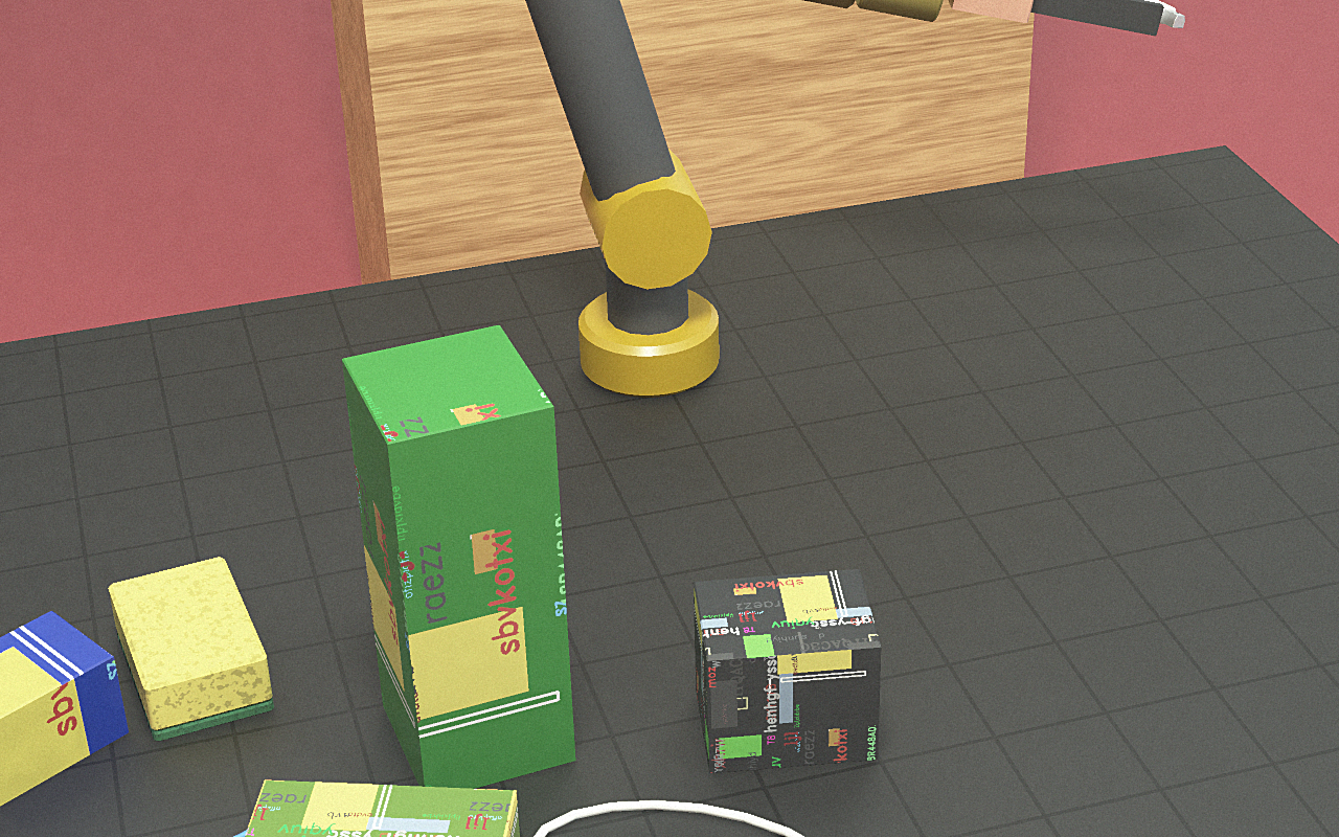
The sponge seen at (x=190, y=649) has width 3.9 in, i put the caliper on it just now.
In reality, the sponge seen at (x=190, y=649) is 3.9 in wide.
